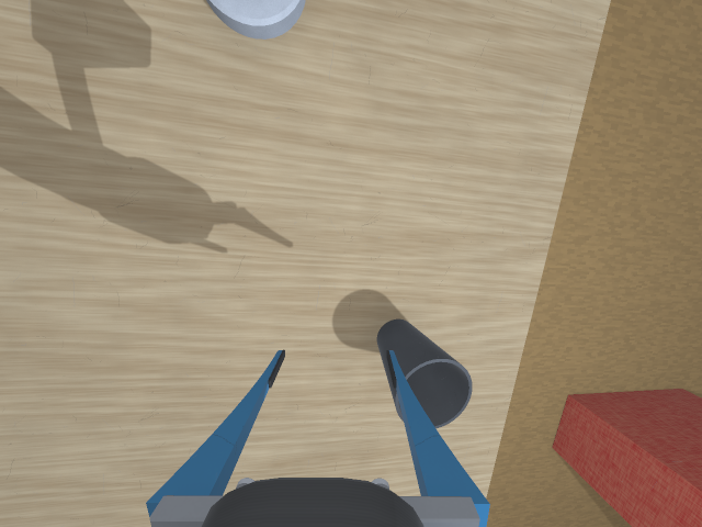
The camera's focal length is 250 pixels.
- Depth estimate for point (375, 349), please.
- Around 311 mm
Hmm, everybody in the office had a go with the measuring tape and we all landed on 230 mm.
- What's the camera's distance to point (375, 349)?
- 230 mm
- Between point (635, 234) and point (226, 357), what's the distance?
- Around 1256 mm
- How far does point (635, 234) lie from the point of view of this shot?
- Around 842 mm
